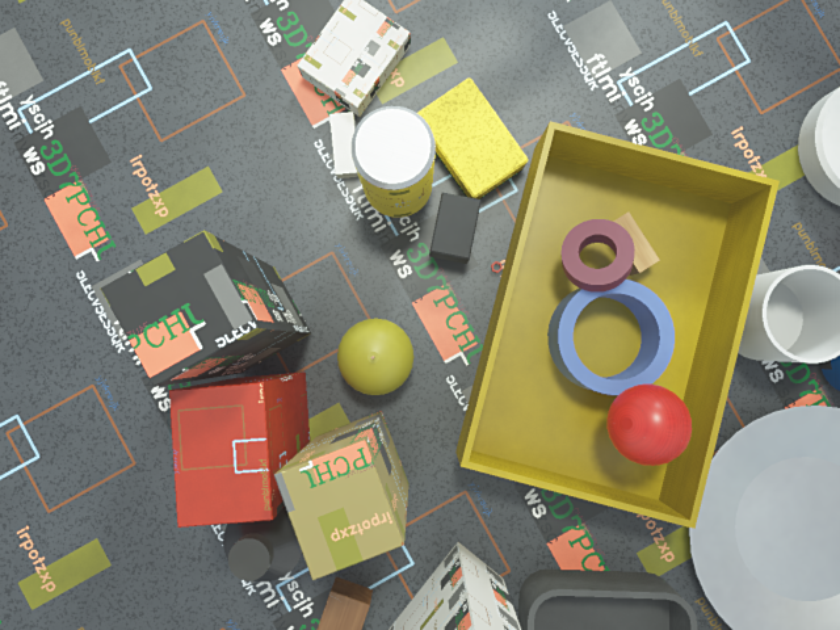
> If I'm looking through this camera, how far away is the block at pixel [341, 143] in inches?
24.2 in
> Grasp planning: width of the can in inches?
2.4 in
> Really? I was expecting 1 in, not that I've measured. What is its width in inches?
2.4 in
